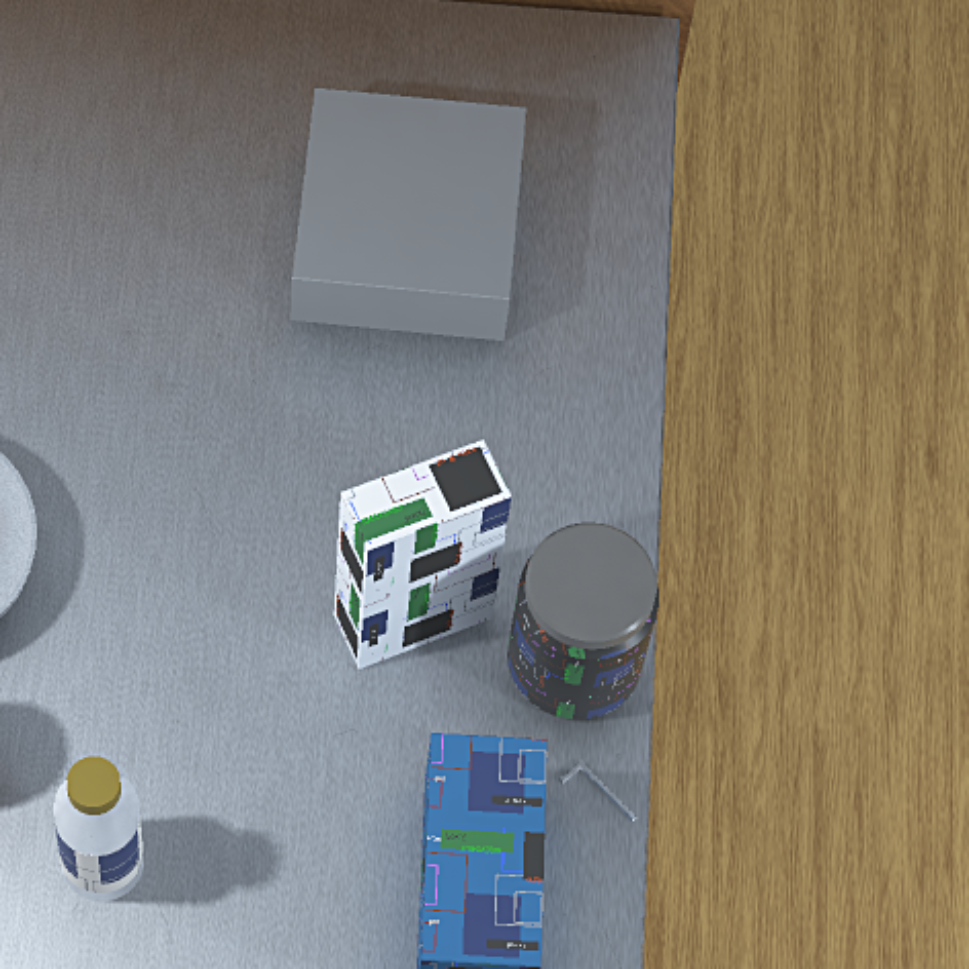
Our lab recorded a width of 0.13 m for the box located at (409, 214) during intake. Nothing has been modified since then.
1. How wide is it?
0.13 m
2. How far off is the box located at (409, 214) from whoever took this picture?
2.06 m
